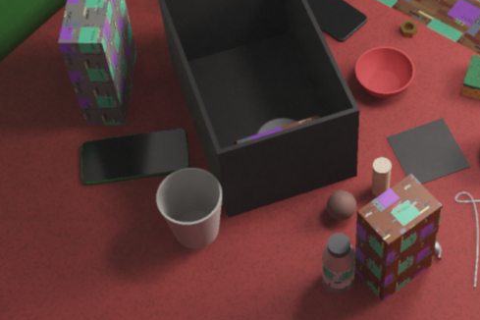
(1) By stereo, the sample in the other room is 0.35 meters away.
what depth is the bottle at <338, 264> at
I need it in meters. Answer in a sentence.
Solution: Its depth is about 1.34 meters.
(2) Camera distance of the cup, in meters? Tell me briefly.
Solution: Depth: 1.47 meters.
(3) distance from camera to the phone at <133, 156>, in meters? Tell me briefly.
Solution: Roughly 1.53 meters.
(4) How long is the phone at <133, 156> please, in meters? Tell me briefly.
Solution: 0.16 meters.
